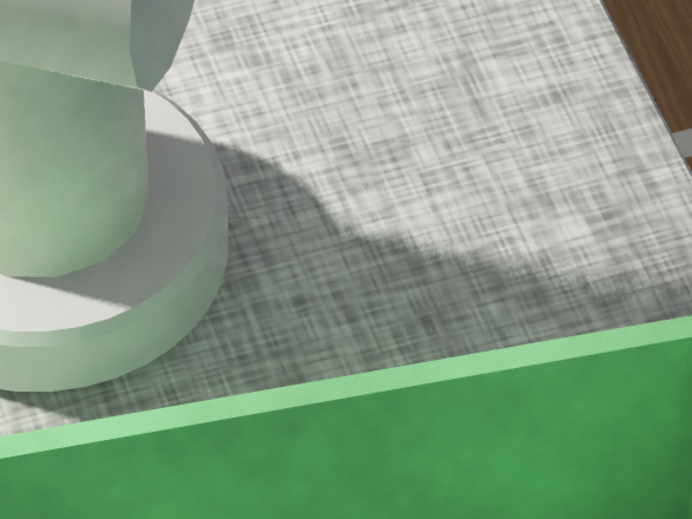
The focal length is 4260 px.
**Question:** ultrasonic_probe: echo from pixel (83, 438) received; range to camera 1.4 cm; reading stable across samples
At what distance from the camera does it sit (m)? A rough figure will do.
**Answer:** It looks closer to 1.4 m, so I'd double-check that 1.4 cm.

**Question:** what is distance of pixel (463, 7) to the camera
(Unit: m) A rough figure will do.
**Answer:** 1.7 m

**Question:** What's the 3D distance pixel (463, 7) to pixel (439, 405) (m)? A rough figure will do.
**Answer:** 0.3 m

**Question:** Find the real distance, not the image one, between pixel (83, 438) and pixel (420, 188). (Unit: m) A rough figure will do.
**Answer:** 0.3 m

